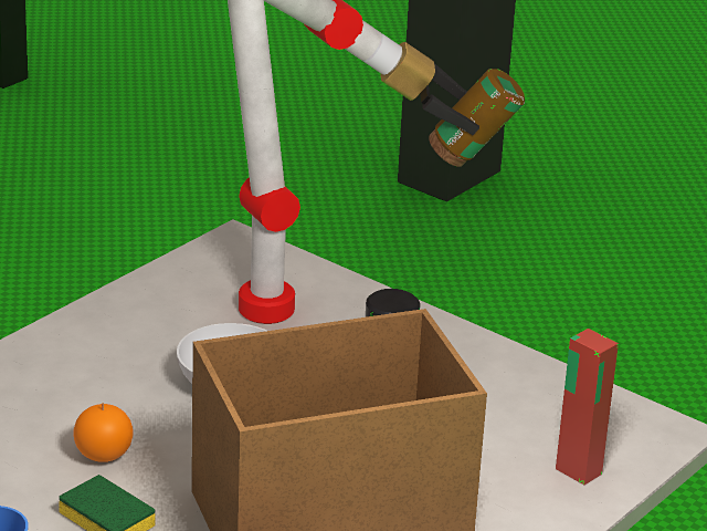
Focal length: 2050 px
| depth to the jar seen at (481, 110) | 2.9 m |
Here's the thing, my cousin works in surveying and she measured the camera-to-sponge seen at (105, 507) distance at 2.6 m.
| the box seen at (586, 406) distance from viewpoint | 2.7 m |
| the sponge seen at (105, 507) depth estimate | 2.6 m |
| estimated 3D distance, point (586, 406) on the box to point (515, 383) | 0.3 m |
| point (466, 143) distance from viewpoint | 3.1 m |
